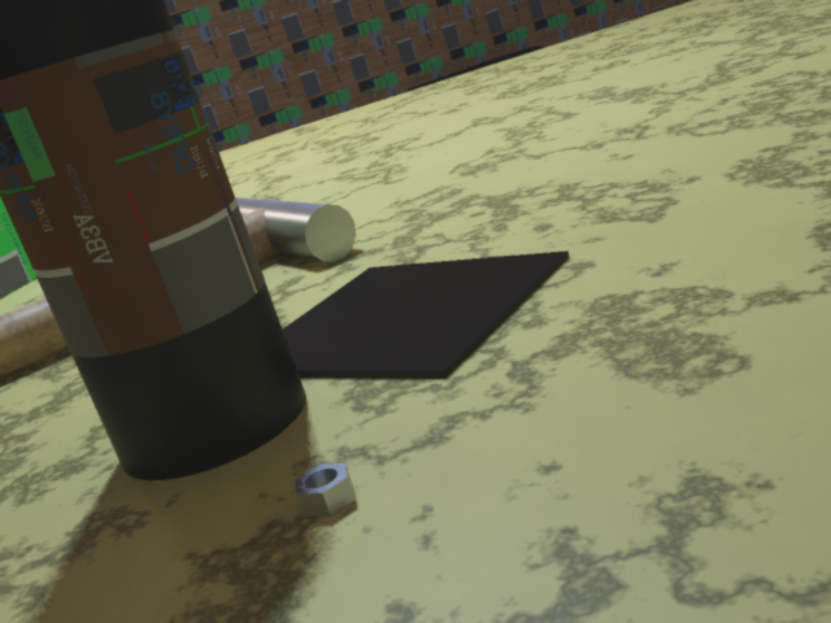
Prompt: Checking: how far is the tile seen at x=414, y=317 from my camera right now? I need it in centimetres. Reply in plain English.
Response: The camera sees the tile seen at x=414, y=317 at a depth of 32.2 cm.

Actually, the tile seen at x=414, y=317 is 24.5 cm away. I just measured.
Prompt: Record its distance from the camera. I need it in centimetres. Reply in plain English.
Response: Seen from the camera, the tile seen at x=414, y=317 lies at a depth of 24.5 cm.

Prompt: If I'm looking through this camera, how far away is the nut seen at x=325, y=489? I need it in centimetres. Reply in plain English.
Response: The nut seen at x=325, y=489 has a depth from the camera of 16.5 cm.

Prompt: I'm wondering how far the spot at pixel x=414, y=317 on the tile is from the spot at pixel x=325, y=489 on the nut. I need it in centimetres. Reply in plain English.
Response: Measured in 3D, the distance from the spot at pixel x=325, y=489 on the nut to the spot at pixel x=414, y=317 on the tile is 8.7 cm.

